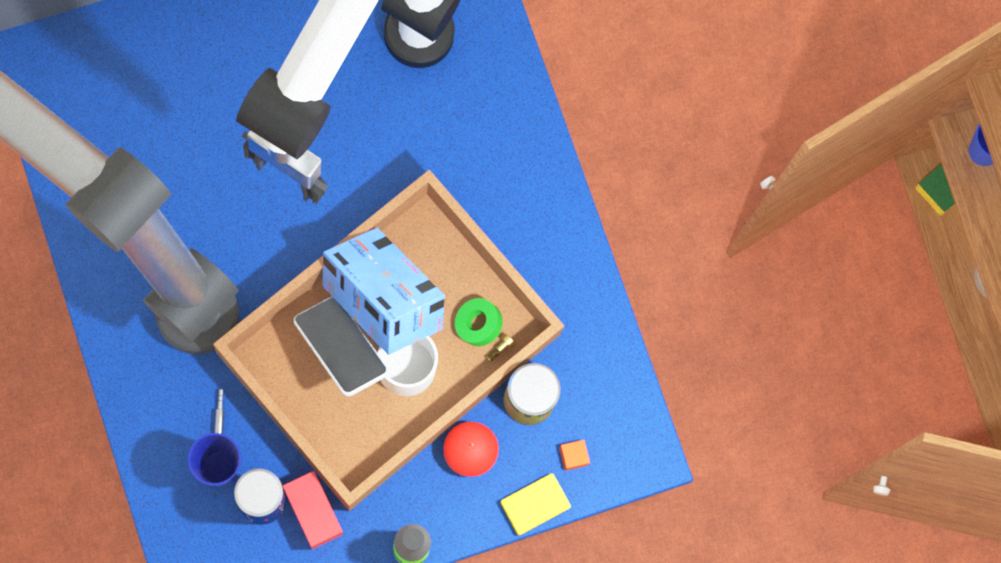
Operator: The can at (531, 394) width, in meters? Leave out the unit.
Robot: 0.07
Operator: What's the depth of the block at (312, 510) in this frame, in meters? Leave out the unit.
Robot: 3.22
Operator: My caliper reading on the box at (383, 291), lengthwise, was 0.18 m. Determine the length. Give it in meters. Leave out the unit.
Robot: 0.18
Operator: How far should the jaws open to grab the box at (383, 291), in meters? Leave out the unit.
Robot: 0.11
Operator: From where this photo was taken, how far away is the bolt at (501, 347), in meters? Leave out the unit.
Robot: 3.28
